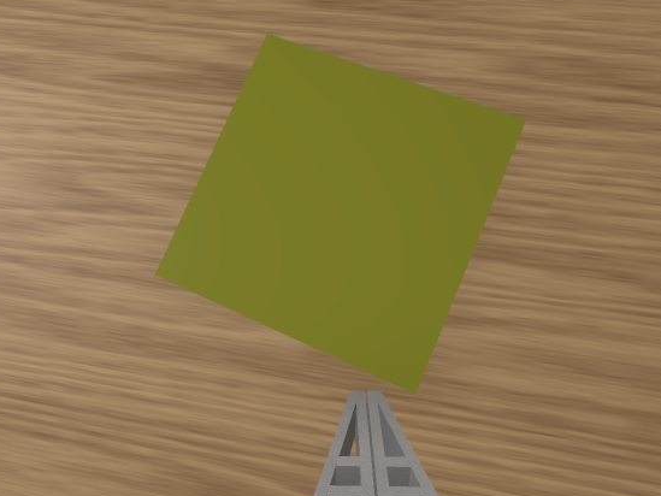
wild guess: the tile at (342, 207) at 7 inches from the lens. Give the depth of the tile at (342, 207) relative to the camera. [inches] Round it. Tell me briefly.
Around 6 inches.
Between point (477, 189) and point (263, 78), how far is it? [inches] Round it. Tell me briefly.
Looks like 4 inches.
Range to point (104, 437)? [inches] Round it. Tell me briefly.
6 inches, roughly.
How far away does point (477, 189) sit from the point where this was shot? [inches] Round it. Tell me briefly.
6 inches, roughly.
